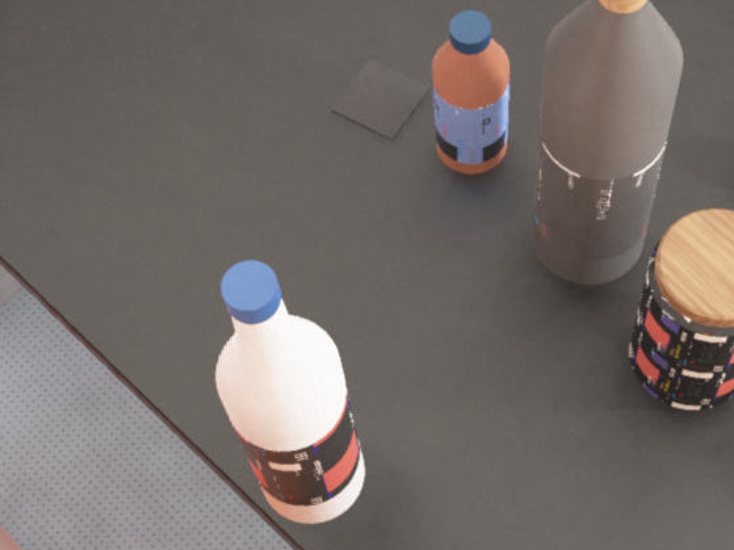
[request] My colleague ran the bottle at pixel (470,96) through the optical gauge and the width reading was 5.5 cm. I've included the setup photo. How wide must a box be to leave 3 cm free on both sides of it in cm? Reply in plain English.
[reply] Going by the figure you gave, it's 11.5 cm.
